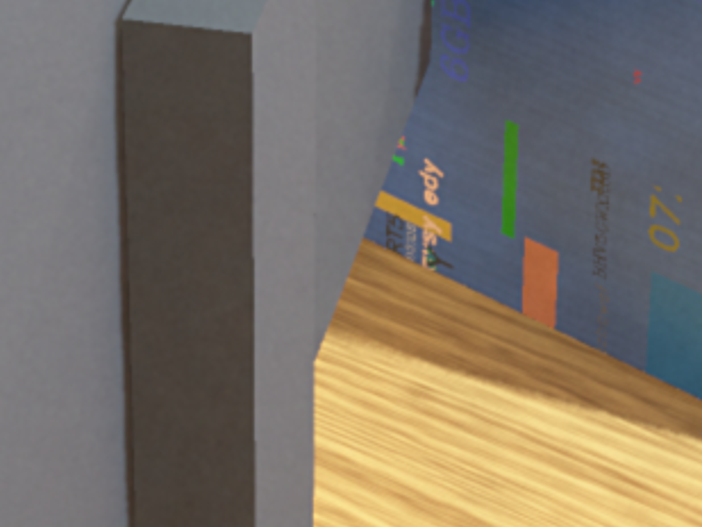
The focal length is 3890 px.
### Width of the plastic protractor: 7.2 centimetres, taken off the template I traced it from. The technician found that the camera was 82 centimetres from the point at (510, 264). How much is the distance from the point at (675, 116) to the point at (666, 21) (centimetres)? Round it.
2 centimetres.

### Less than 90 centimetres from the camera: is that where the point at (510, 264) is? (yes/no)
Yes.

